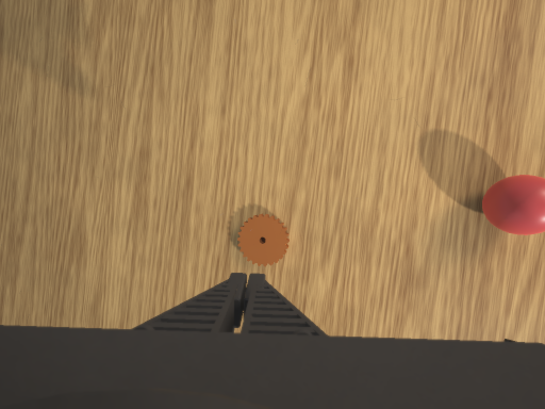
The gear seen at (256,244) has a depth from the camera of 8.4 inches.
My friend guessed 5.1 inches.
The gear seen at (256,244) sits 8.4 inches from the camera.
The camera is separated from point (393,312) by 7.9 inches.
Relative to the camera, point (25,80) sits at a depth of 10.2 inches.
